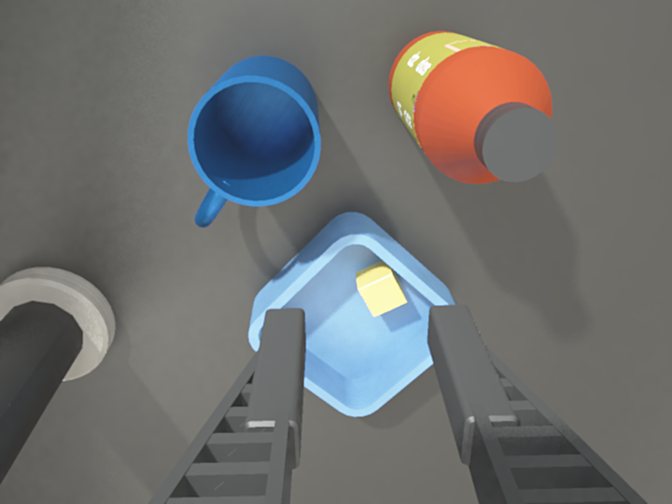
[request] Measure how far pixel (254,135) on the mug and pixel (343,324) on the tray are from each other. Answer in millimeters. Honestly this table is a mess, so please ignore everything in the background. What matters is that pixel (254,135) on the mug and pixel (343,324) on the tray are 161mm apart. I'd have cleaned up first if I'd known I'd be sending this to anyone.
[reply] 161mm
